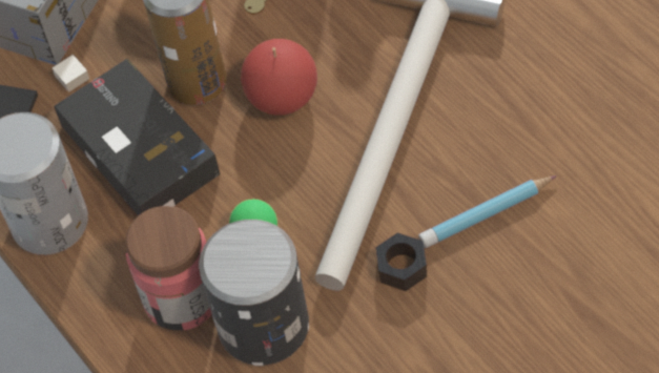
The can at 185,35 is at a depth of 1.4 m.
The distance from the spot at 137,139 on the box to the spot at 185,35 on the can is 0.1 m.
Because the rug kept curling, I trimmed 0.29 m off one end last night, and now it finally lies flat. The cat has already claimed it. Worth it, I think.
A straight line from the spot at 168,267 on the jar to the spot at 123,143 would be 0.18 m long.
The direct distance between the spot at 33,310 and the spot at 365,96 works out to 0.79 m.
